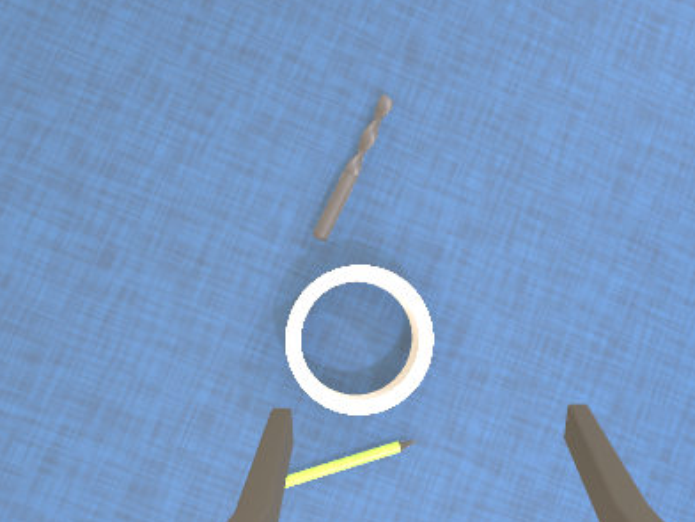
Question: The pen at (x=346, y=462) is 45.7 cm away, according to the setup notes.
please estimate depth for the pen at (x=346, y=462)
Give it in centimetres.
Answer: 45.7 cm

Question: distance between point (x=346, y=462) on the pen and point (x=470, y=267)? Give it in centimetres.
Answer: 17.7 cm

